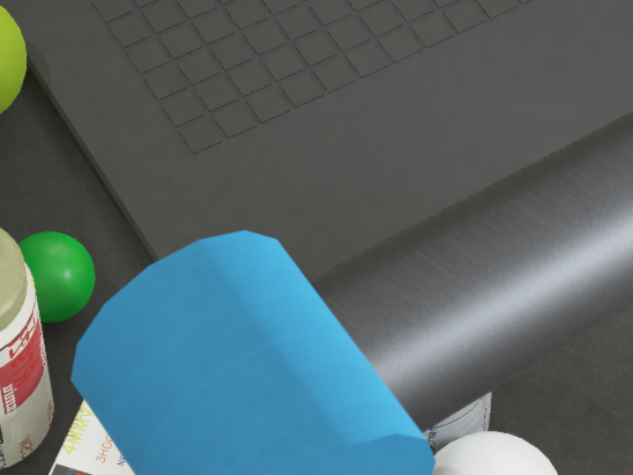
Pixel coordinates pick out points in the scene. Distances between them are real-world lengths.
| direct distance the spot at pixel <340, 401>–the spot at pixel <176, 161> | 725mm |
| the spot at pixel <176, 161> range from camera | 1390mm |
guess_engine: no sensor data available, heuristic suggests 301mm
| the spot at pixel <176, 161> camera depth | 1390mm |
